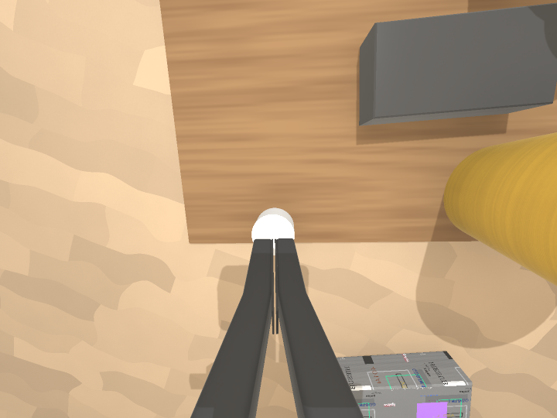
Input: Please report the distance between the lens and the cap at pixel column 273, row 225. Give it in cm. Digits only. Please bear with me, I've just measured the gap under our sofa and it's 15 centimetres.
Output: 10.9
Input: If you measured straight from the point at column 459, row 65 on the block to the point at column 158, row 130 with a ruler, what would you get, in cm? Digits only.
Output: 14.3
